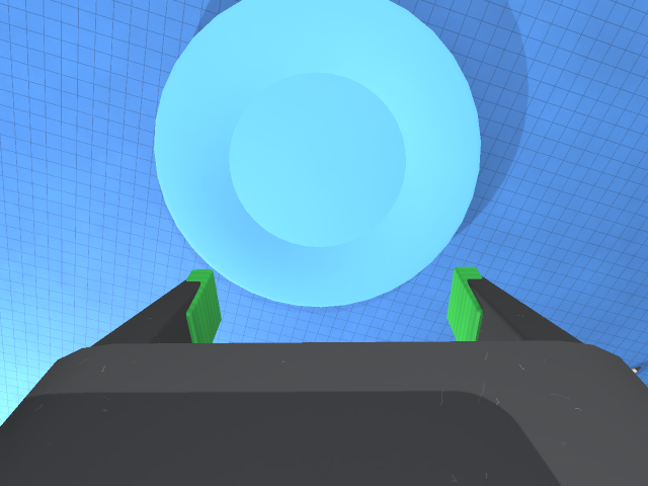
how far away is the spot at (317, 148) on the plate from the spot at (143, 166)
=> About 12.8 cm, straight-line.
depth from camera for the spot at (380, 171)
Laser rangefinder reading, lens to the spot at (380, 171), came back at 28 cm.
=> You said it's 28 cm.
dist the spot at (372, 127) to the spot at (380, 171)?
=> I get 3.2 cm.
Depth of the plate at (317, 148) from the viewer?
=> It's 27.3 cm away.
